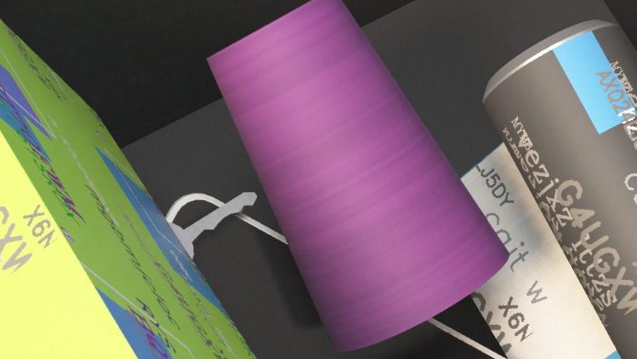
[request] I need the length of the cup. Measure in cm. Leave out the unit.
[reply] 10.6
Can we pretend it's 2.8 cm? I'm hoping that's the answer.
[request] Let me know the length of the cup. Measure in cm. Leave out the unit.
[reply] 10.6
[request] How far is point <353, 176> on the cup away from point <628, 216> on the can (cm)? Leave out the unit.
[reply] 9.1
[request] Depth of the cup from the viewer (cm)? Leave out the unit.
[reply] 51.6
